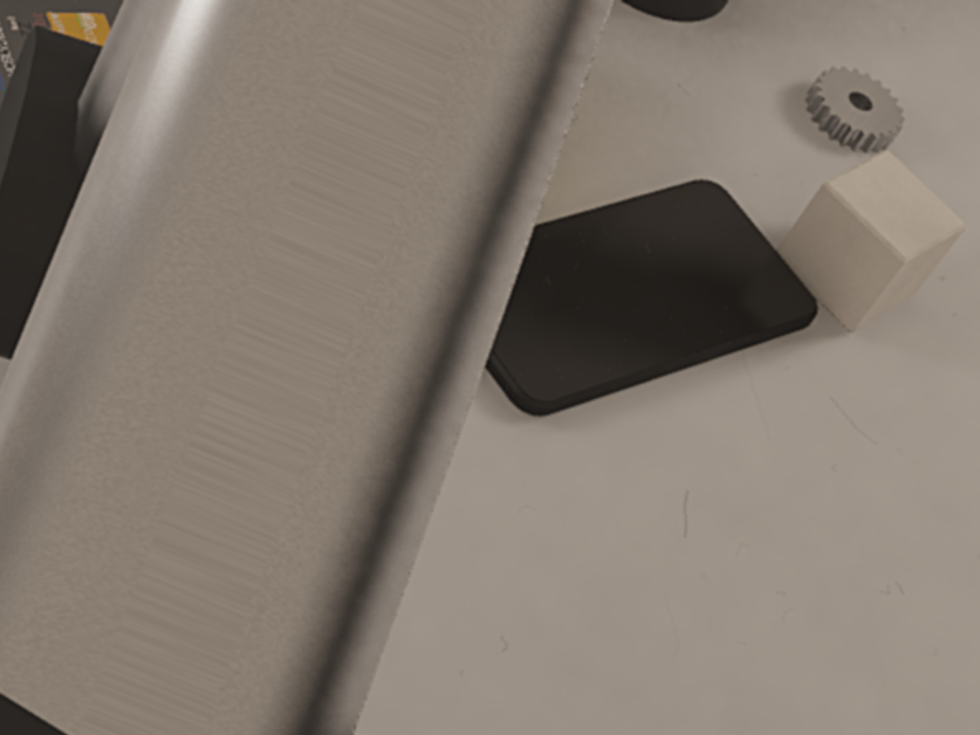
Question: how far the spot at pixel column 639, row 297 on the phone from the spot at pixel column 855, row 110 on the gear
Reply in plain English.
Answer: The vector from the spot at pixel column 639, row 297 on the phone to the spot at pixel column 855, row 110 on the gear has a length of 180 millimetres.

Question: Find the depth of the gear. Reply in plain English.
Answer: The camera sees the gear at a depth of 1147 millimetres.

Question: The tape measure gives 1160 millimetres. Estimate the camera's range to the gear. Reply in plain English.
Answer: The gear has a depth from the camera of 1160 millimetres.

